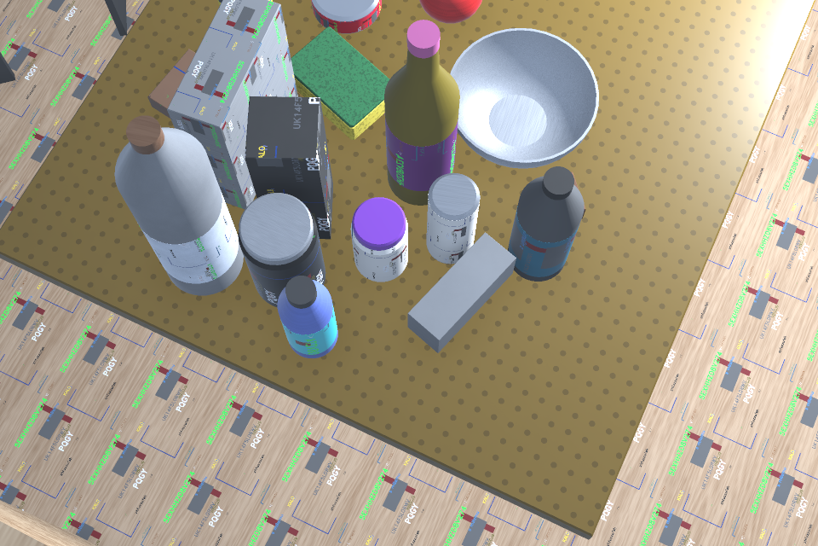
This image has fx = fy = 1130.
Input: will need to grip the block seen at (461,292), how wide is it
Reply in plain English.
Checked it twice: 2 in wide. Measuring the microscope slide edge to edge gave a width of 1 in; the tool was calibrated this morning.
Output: No need to estimate: it's 2 in.
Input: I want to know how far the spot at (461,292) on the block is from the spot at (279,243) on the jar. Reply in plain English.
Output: Straight line: 8.2 in.
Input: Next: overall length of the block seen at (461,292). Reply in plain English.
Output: 5.1 in.
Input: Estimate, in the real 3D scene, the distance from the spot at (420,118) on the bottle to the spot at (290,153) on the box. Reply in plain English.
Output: I get 5.1 in.
